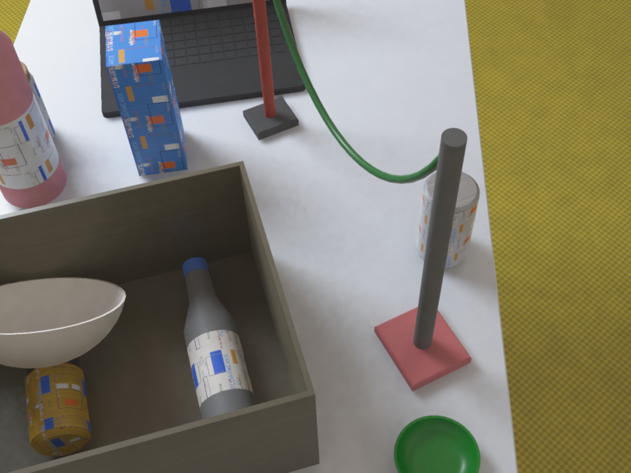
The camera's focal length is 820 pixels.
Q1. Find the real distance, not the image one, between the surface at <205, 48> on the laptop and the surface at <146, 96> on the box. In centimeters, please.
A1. 27.9 centimetres.

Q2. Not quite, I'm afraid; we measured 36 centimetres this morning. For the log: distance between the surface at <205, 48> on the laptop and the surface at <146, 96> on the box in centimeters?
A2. 36 centimetres.

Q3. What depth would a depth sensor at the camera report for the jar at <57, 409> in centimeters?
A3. 112.5 centimetres.

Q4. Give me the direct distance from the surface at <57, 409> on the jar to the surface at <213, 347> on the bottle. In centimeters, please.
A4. 22.4 centimetres.

